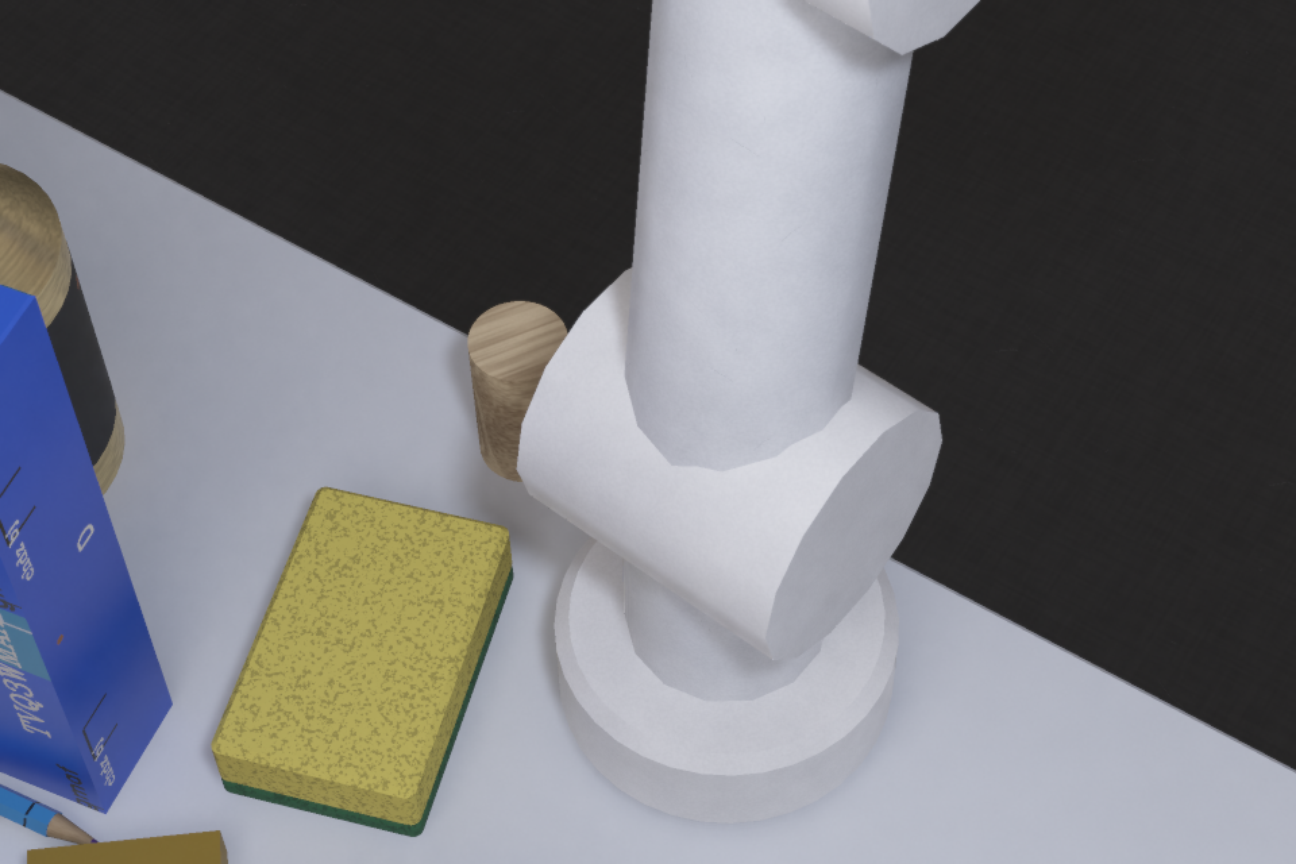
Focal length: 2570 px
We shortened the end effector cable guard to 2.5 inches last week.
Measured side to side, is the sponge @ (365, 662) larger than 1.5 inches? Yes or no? yes
